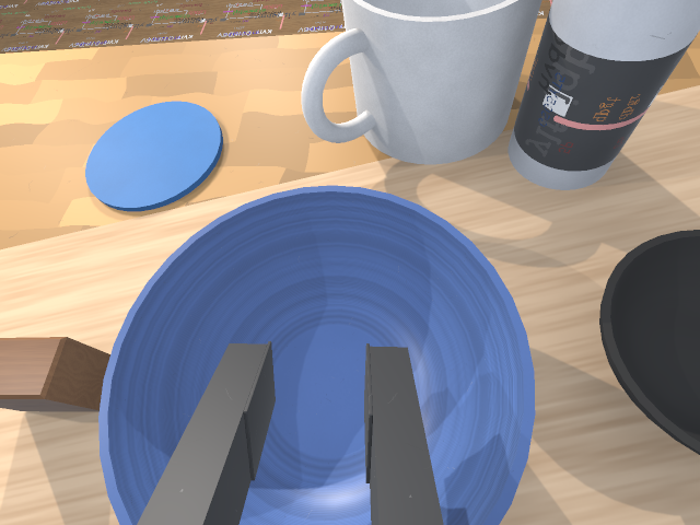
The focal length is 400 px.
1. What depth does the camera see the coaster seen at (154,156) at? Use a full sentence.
The camera is separated from the coaster seen at (154,156) by 25.3 centimeters.
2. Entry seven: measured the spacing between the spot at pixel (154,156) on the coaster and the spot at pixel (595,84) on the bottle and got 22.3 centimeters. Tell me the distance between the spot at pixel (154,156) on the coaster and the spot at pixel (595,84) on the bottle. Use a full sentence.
Measured in 3D, the distance from the spot at pixel (154,156) on the coaster to the spot at pixel (595,84) on the bottle is 22.3 centimeters.
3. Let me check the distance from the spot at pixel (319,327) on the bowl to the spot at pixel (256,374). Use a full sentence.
The distance from the spot at pixel (319,327) on the bowl to the spot at pixel (256,374) is 7.2 centimeters.
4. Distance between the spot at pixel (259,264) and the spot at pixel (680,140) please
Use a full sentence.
The direct distance between the spot at pixel (259,264) and the spot at pixel (680,140) works out to 21.4 centimeters.
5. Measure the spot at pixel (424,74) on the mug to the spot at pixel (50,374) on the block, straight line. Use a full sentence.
Going straight from the spot at pixel (424,74) on the mug to the spot at pixel (50,374) on the block covers 18.3 centimeters.
